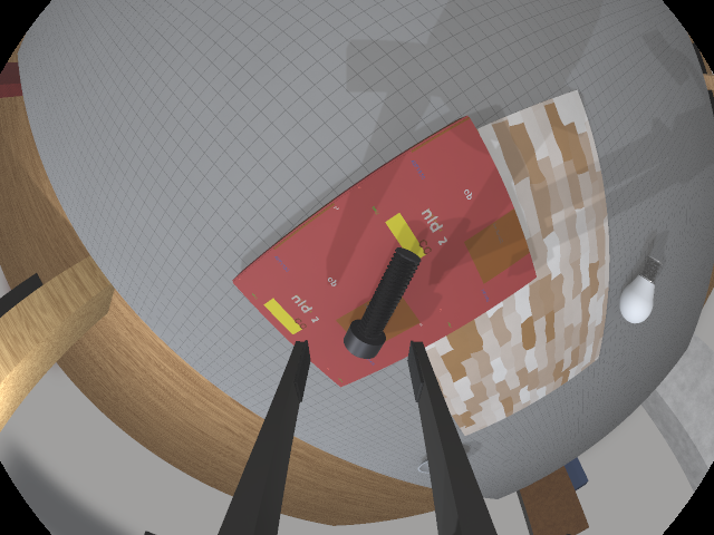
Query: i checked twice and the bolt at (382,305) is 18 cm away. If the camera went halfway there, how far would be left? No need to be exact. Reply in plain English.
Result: It works out to 9 cm.
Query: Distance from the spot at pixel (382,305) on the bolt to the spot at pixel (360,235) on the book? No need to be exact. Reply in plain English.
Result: Straight line: 5 cm.
